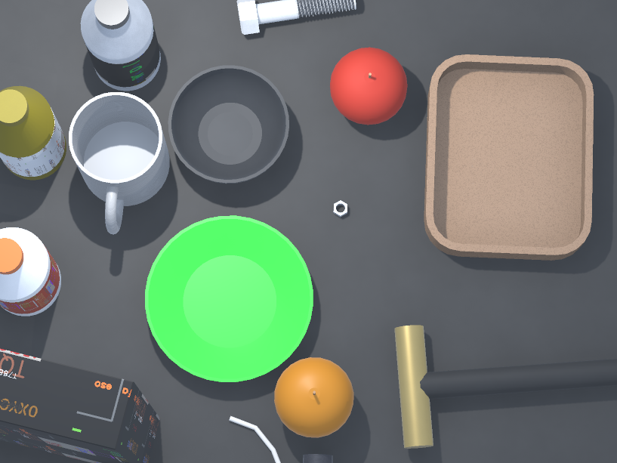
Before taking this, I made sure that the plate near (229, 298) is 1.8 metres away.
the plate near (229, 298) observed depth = 1.8 metres
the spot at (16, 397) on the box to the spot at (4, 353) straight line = 0.03 metres
